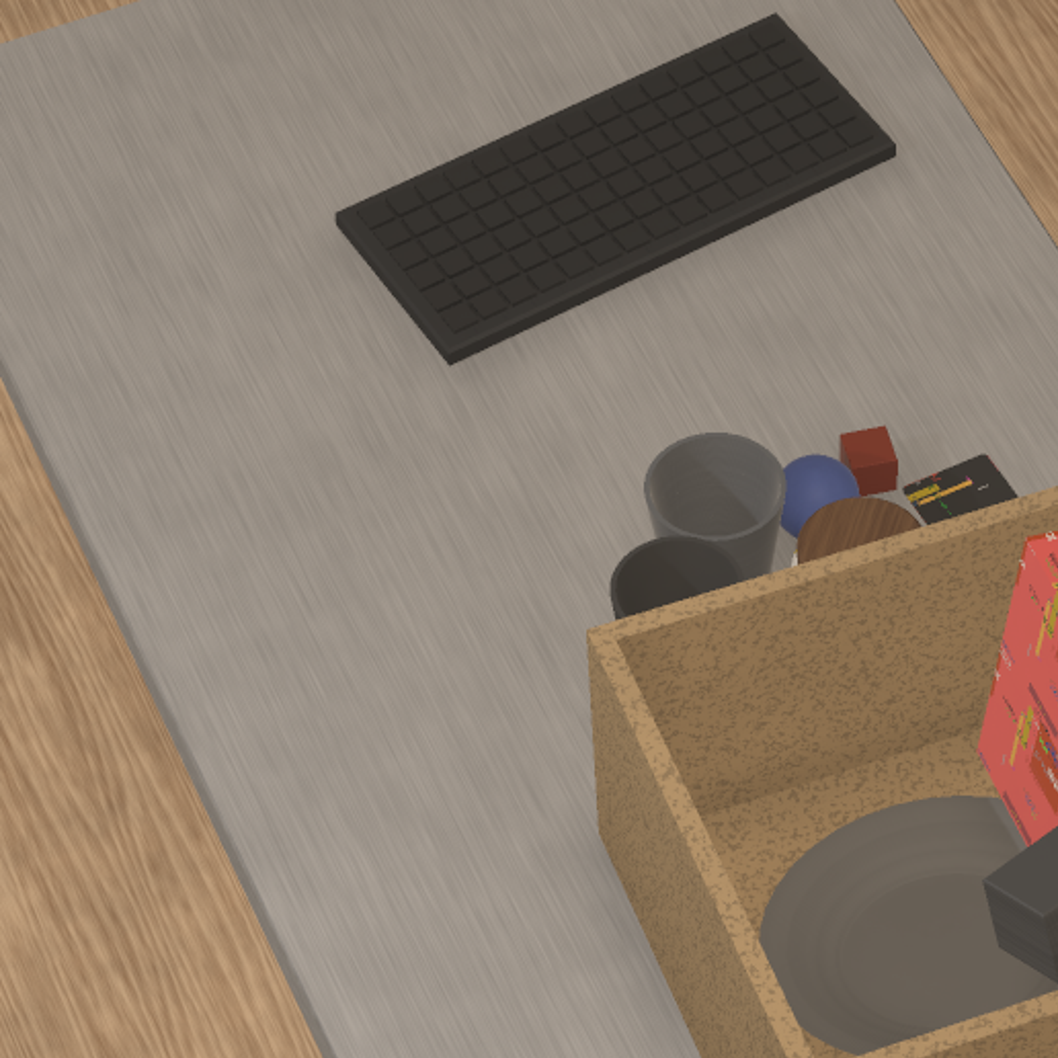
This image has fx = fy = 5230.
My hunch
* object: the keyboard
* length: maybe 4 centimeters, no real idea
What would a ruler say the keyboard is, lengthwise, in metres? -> Around 0.3 meters long.
